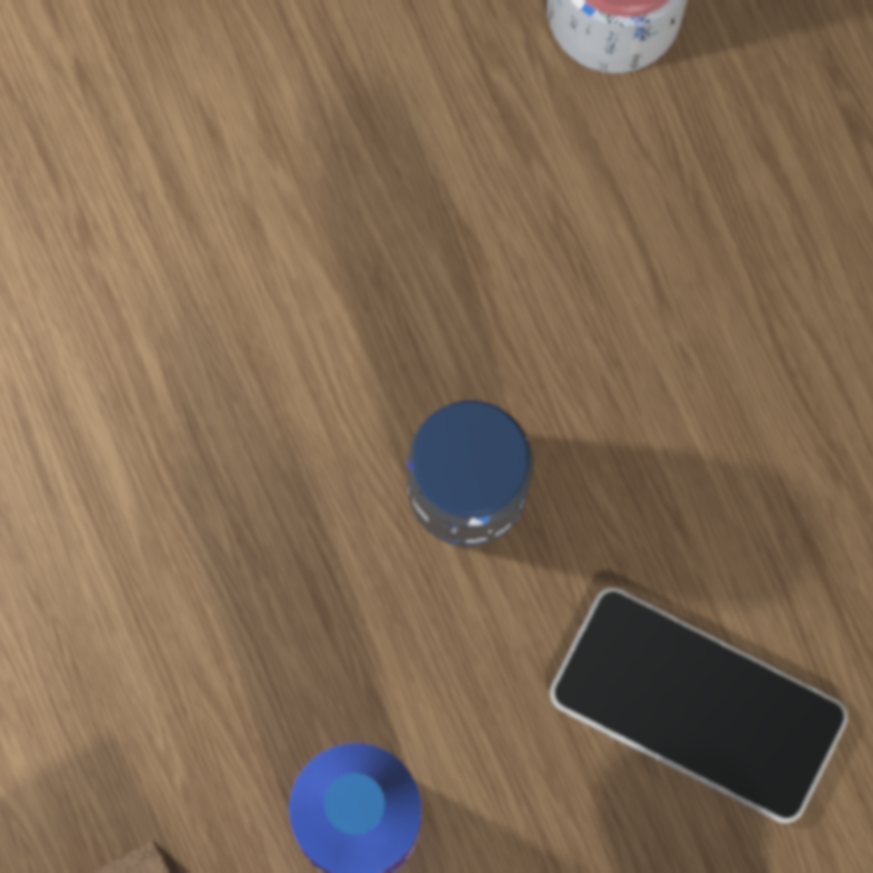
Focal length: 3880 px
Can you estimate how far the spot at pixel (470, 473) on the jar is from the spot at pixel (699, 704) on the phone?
about 0.2 metres

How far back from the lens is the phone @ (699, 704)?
about 2.1 metres

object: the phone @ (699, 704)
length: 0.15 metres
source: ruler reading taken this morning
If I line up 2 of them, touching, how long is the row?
0.3 metres

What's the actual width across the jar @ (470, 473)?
about 0.06 metres

